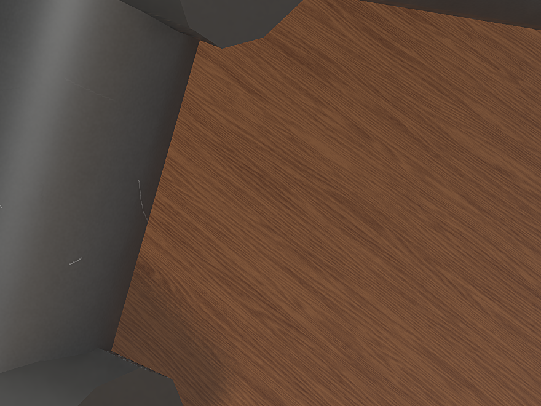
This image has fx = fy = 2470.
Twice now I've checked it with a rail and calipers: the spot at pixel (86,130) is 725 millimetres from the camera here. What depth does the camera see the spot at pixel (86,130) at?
725 millimetres

